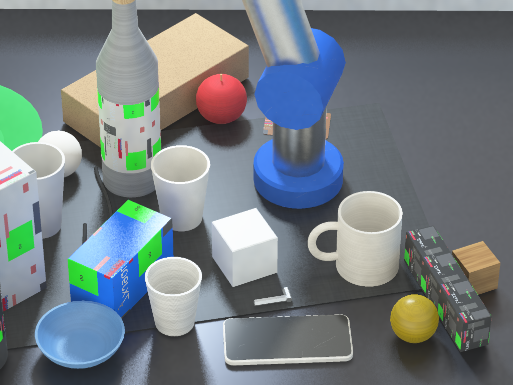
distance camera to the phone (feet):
7.8
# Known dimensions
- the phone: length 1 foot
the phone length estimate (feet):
1
